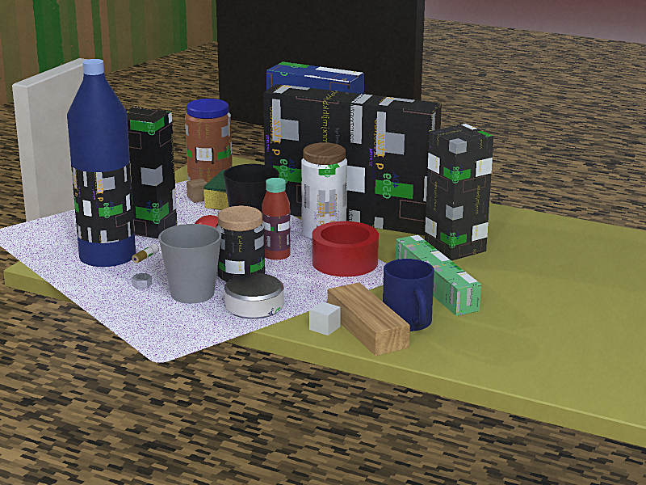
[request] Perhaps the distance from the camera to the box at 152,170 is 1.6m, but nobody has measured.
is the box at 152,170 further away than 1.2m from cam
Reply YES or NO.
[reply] YES
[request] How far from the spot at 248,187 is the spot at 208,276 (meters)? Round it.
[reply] 0.2m
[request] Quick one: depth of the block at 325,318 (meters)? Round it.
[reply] 1.6m
